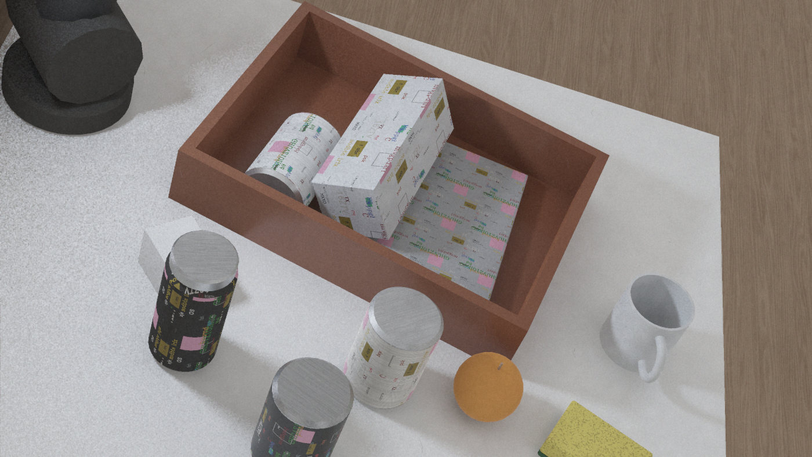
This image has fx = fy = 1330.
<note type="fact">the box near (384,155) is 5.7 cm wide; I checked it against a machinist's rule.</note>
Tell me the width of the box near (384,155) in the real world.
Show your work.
Real size ~ 5.7 cm (as stated)
There's nothing to calculate: the width is 5.7 cm.
